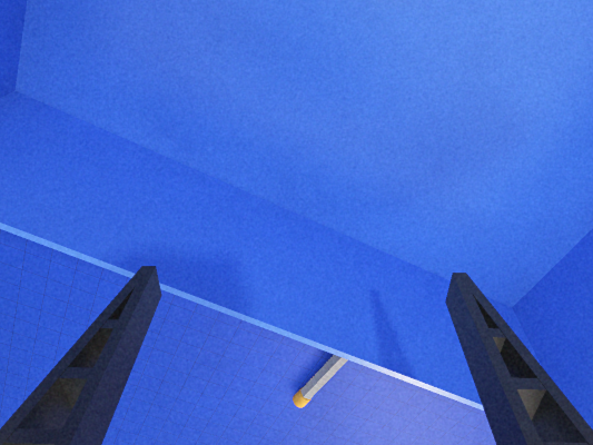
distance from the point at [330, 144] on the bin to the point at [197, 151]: 5.6 centimeters
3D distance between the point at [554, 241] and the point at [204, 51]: 17.3 centimeters
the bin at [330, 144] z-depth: 18.3 centimeters
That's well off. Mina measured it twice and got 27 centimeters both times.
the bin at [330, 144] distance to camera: 27 centimeters
